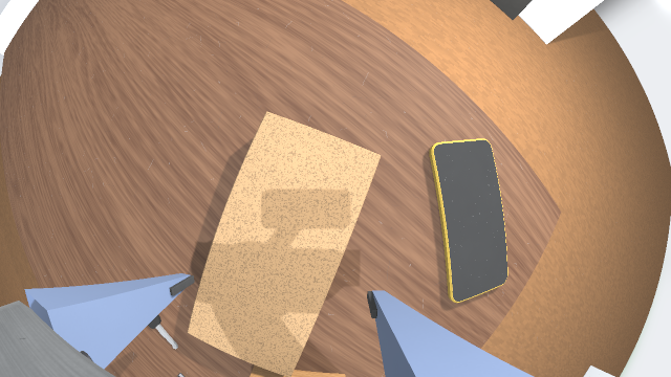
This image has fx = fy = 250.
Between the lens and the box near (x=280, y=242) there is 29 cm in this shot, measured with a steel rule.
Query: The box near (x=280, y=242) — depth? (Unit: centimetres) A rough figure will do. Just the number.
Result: 29
